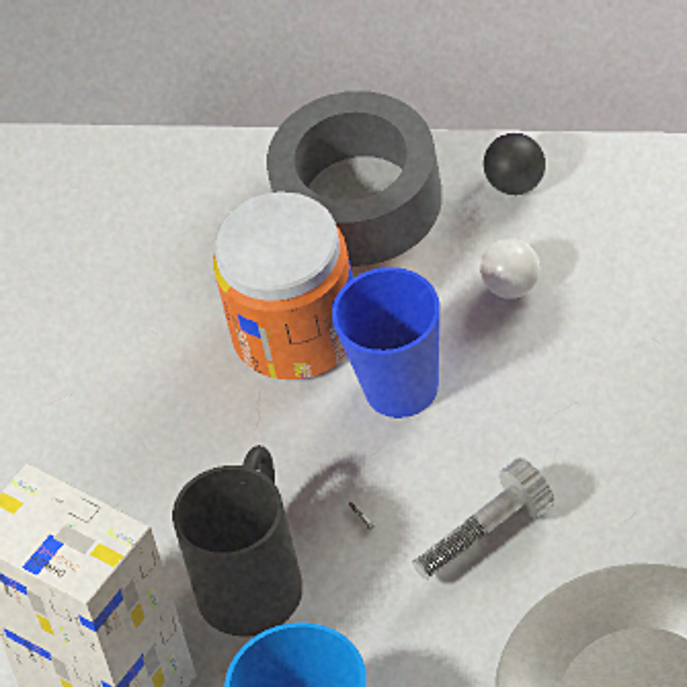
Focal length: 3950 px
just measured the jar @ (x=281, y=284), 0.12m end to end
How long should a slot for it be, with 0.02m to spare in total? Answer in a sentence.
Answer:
It works out to 0.14m.
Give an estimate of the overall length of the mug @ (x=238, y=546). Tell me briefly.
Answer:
0.11m.
